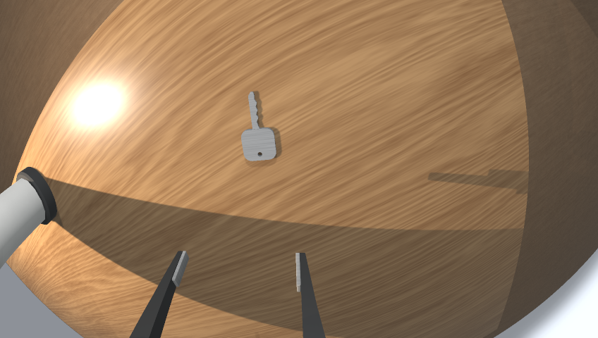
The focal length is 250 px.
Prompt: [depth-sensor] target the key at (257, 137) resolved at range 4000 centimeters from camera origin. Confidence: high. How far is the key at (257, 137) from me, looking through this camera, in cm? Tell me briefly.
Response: That 4000 centimeters doesn't fit this picture. I'd estimate 20.2 centimeters.

